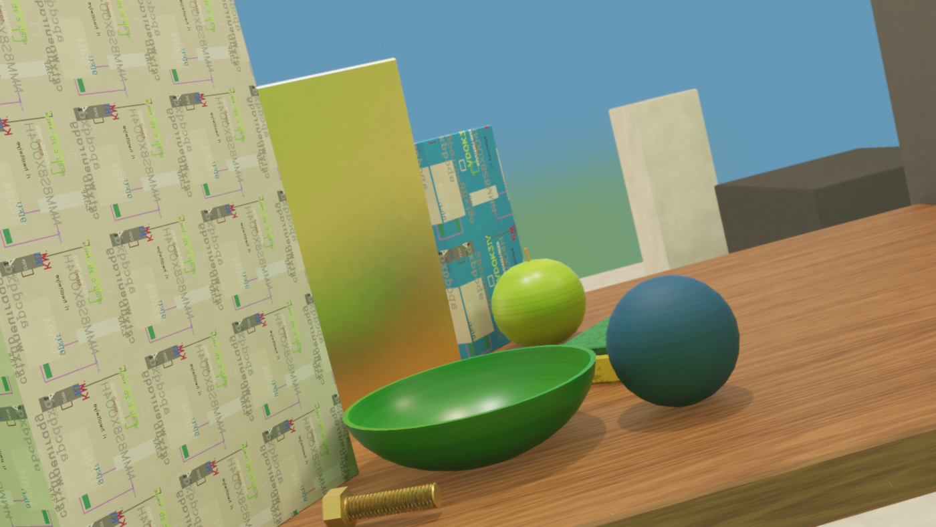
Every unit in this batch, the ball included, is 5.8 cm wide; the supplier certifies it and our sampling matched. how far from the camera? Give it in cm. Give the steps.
True size = 5.8 cm (as stated)
Opposite edges: (606, 341), (739, 341)
Size in pixels = 739 - 606 = 133 px
Focal length ≈ 1090 px
Distance = focal length × true size / size in pixels = 1090 × 5.8 / 133 = 47.5 cm
